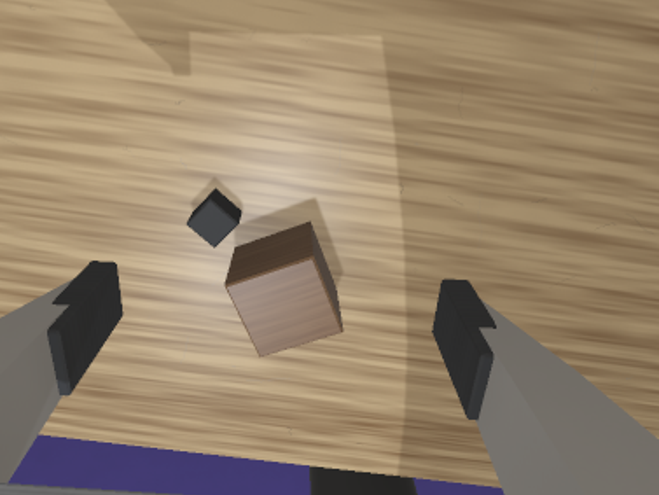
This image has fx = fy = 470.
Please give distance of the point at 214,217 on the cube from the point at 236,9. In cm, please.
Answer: The Euclidean distance from the point at 214,217 on the cube to the point at 236,9 measures 9.9cm.
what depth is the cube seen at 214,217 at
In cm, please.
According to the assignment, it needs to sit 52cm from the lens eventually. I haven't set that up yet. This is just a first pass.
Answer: The camera depth at the cube seen at 214,217 is 23.4cm.
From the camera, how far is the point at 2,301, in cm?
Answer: Relative to the camera, the point at 2,301 sits at a depth of 26.7cm.
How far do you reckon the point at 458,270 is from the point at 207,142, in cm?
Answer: Straight-line distance, the point at 458,270 to the point at 207,142: 15.8cm.
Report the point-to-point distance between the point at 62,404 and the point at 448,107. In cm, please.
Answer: The straight-line distance between the point at 62,404 and the point at 448,107 is 30.2cm.
